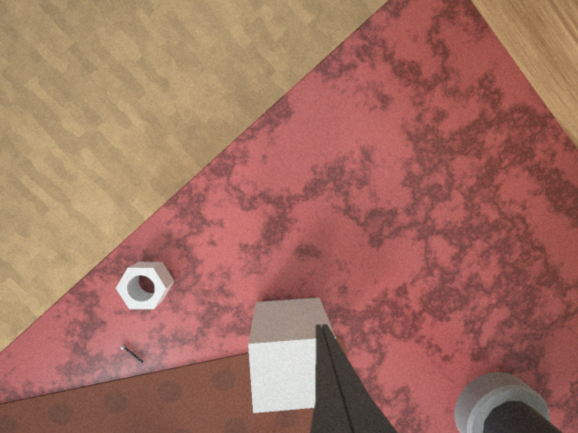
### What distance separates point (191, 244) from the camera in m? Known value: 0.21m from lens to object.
0.21

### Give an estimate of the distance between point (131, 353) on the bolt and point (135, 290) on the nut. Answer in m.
0.055

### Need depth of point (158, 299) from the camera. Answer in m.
0.196

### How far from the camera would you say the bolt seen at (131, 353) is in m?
0.214

